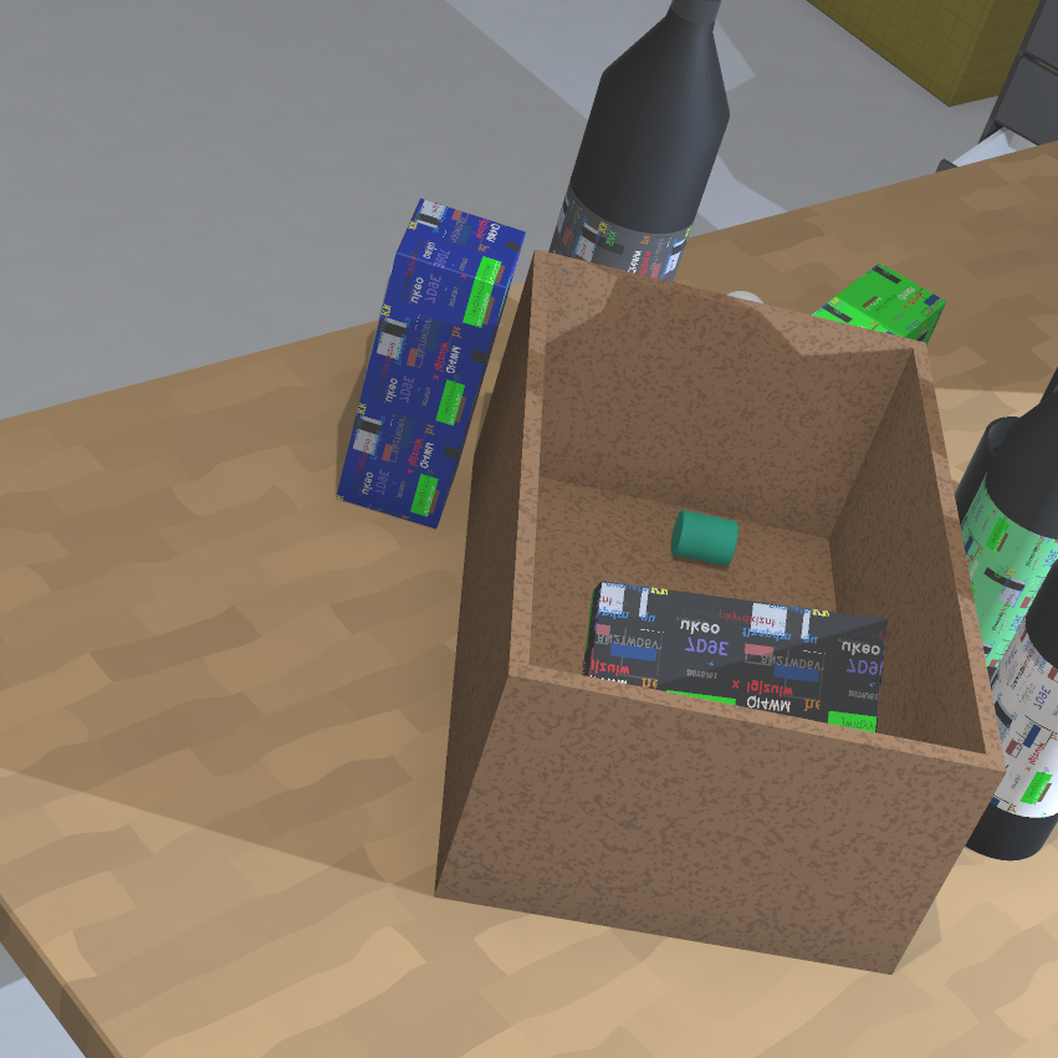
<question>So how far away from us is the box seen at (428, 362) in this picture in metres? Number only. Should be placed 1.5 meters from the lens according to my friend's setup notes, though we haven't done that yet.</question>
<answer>1.27</answer>
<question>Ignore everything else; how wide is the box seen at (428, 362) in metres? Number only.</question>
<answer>0.07</answer>
